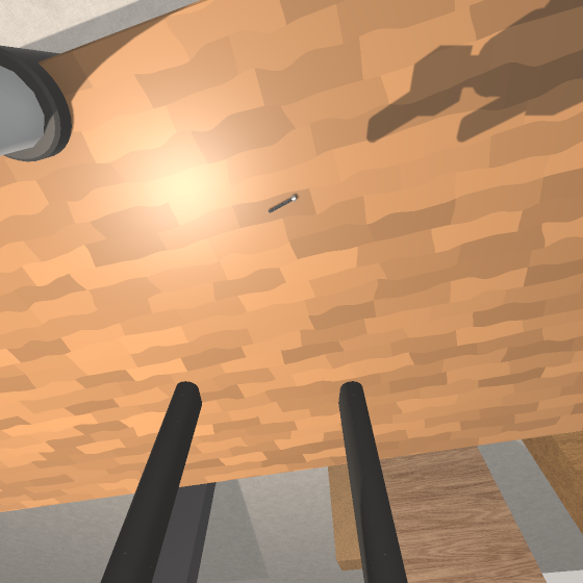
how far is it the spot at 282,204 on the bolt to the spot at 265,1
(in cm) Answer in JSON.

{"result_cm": 16.3}

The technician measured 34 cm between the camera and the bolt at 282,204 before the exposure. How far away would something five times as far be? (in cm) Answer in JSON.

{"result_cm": 170}

